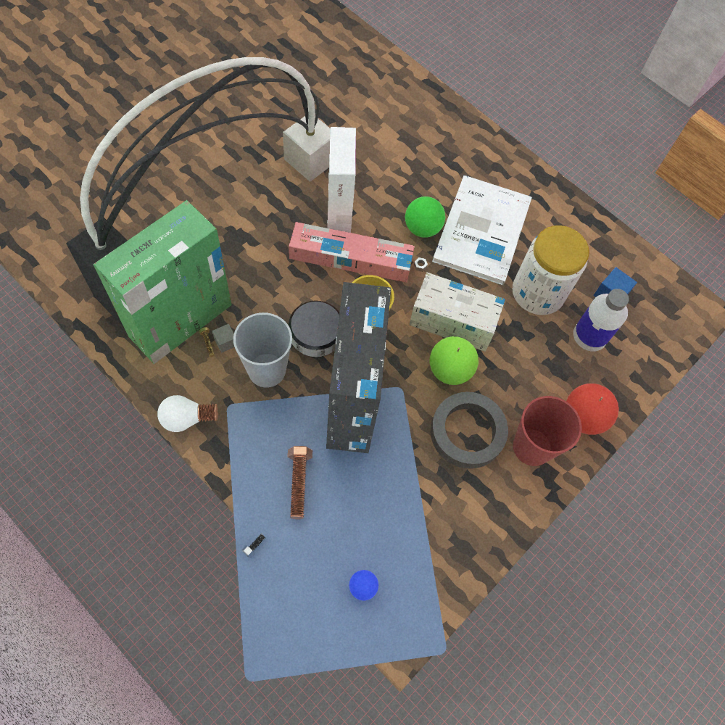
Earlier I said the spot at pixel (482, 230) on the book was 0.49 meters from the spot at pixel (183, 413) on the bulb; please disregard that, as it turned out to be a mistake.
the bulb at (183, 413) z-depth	1.1 meters
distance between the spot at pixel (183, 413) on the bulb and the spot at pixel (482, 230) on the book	0.58 meters
